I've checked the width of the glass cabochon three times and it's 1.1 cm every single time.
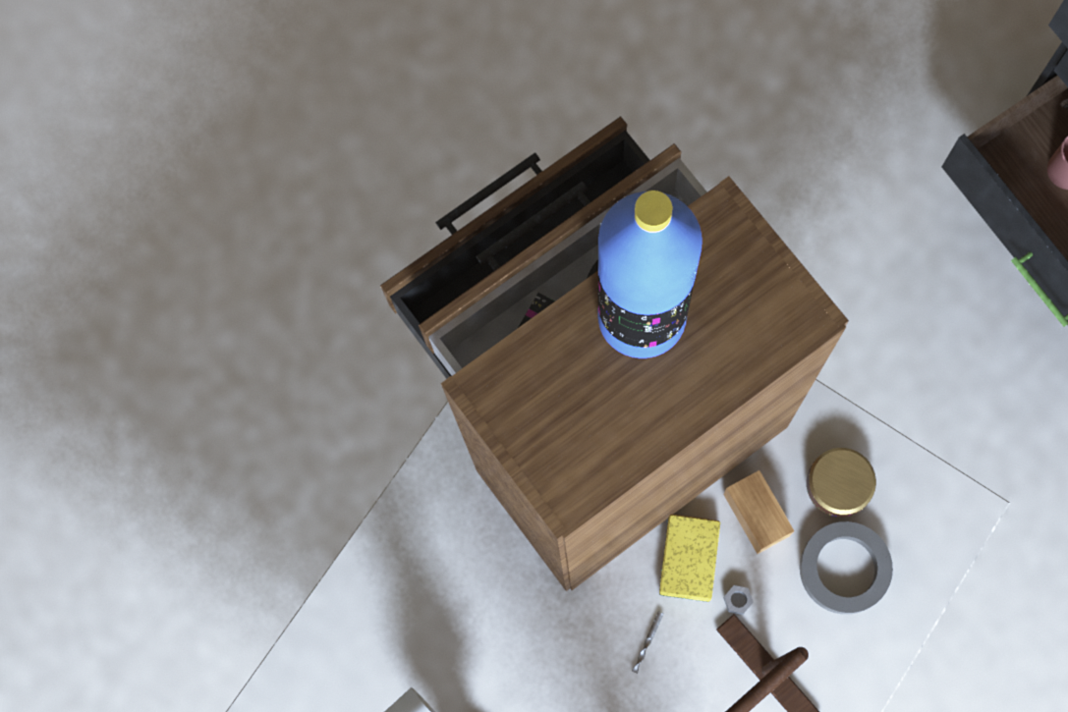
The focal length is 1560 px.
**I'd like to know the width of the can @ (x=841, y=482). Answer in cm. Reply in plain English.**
About 9 cm across.

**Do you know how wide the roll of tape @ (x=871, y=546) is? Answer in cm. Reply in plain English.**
11 cm or so.

